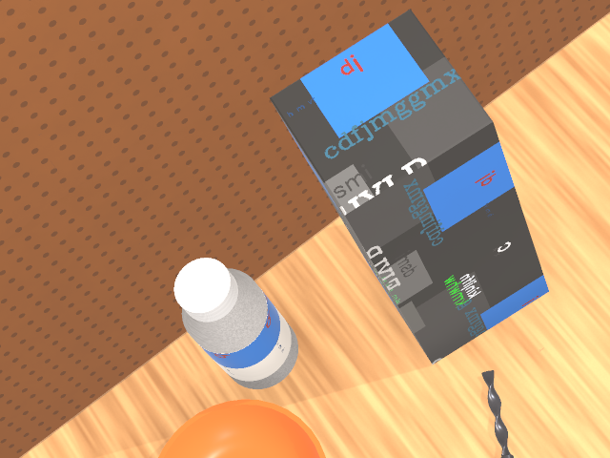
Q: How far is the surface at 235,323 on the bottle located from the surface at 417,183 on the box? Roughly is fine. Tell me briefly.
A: Close to 16 cm.
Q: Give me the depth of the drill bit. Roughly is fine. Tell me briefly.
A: Maybe 80 cm.
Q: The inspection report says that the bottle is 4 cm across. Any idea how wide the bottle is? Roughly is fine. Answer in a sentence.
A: It's 4 cm.
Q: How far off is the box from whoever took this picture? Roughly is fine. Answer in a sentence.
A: It's 61 cm away.
